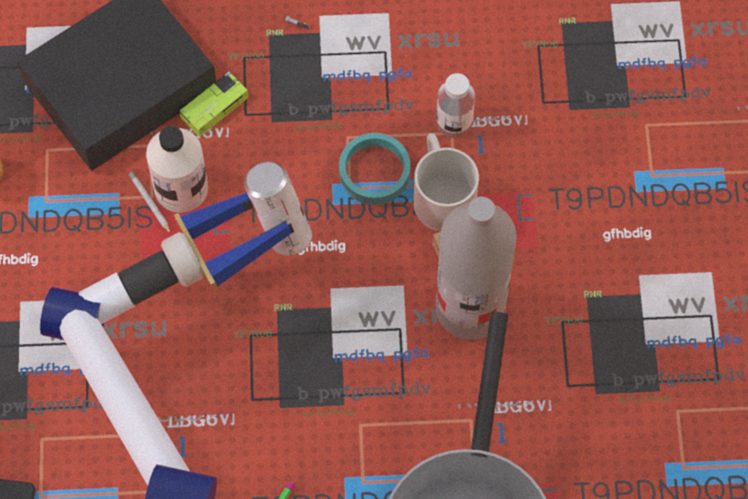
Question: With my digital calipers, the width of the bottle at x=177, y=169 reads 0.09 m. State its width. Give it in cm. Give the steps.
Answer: Physical size: about 9.0 cm (as stated)
So the width is 9.0 cm.
